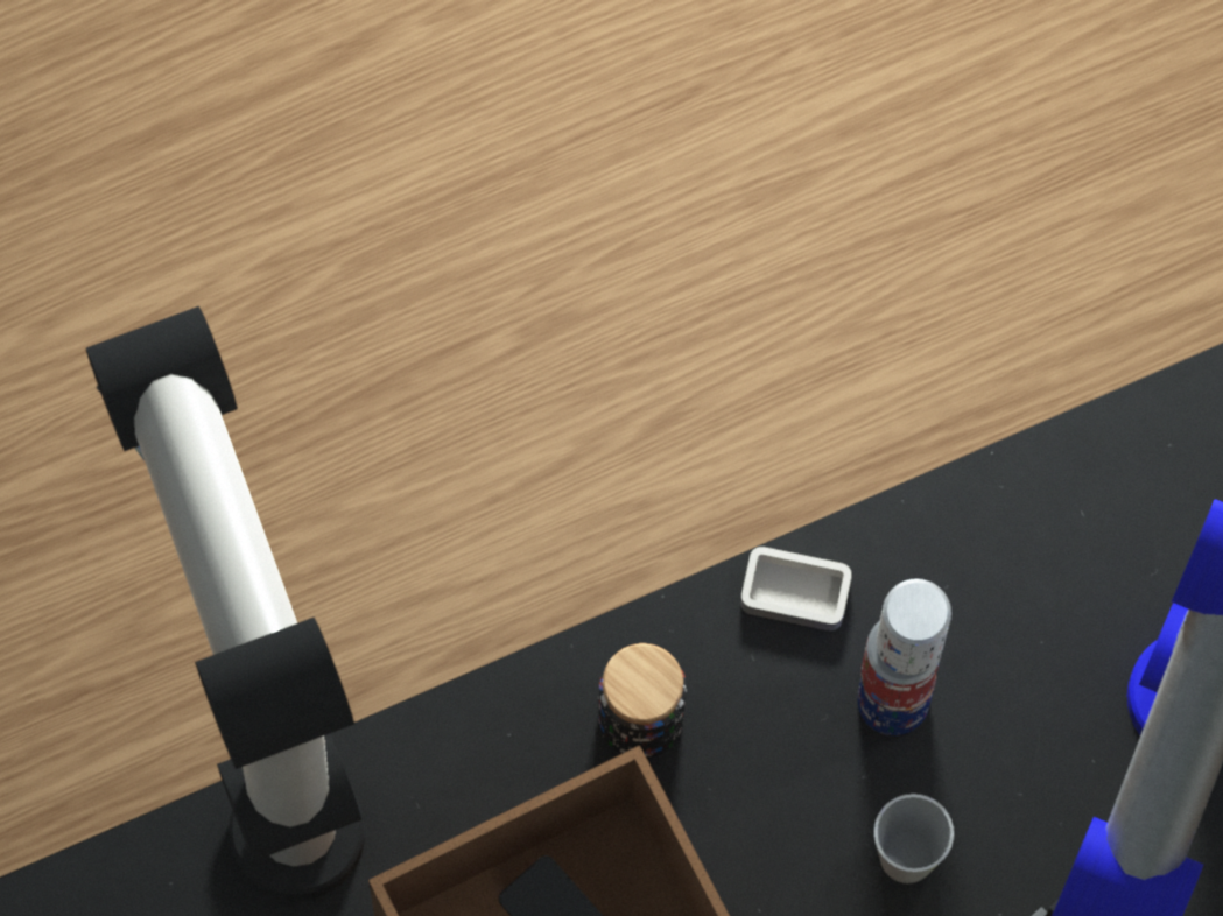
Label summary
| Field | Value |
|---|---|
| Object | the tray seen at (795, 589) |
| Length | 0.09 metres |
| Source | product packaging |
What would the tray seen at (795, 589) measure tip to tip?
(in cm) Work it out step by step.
Physical size = 9.0 cm (from the question)
No estimate is needed, so the answer is 9.0 cm.
